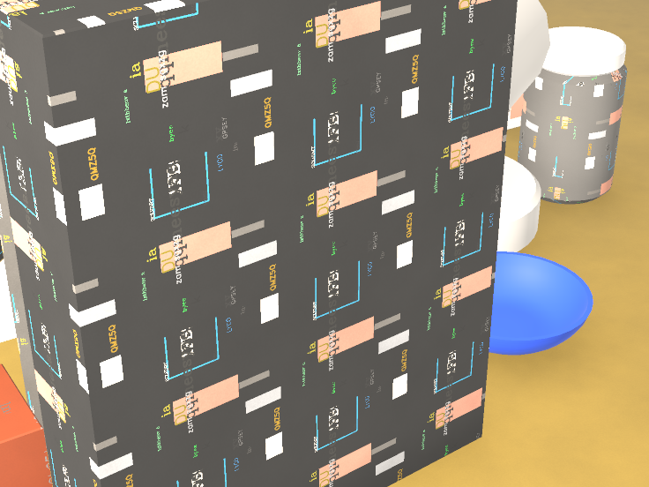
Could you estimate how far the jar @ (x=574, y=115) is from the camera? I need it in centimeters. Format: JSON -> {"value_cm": 84.5}
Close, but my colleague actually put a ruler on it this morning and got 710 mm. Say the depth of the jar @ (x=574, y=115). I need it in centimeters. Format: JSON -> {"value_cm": 71}
